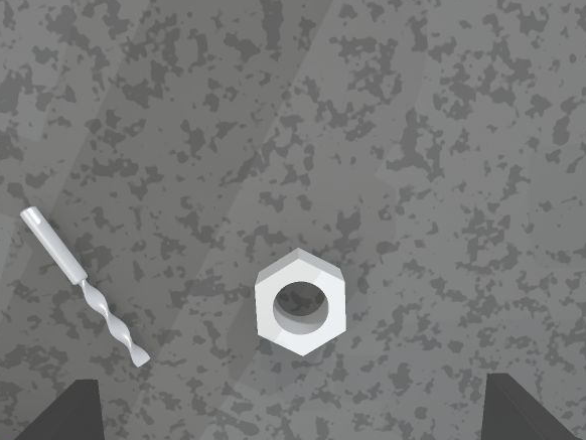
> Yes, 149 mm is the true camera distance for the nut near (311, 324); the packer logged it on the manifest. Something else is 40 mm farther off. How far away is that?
189 mm
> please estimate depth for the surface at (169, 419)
around 167 mm
